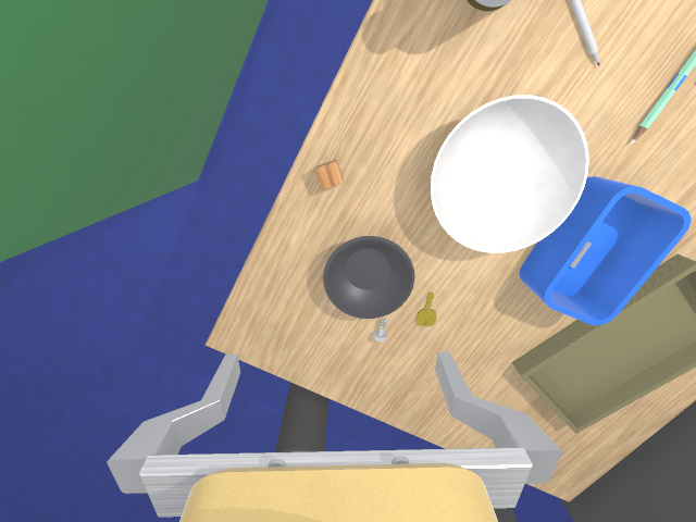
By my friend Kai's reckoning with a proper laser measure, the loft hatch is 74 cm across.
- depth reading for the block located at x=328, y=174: 39.8 cm
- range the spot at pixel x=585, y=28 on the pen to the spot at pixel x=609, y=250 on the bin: 26.8 cm
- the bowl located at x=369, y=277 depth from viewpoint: 47.3 cm
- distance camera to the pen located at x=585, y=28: 35.9 cm
